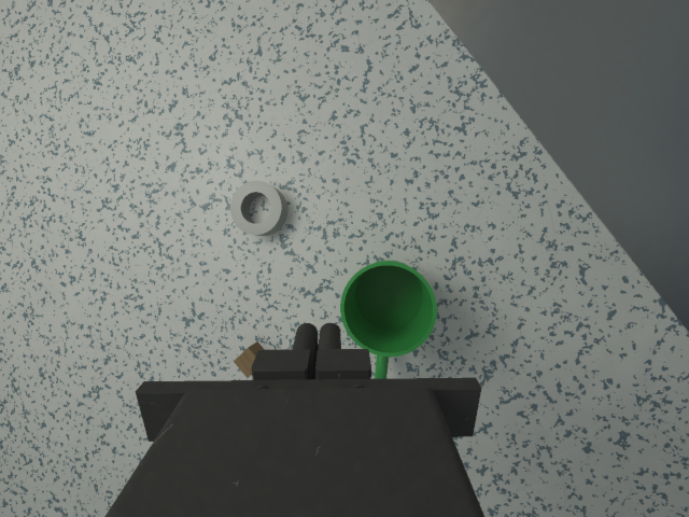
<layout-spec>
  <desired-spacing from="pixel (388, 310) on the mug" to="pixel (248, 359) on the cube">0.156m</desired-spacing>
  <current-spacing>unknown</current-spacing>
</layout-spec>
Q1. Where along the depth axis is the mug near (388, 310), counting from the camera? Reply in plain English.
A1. Depth: 0.299m.

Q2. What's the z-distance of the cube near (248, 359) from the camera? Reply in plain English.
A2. The cube near (248, 359) sits about 0.303m away.

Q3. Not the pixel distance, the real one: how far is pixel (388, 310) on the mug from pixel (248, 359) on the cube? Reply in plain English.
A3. It comes to 0.149m.

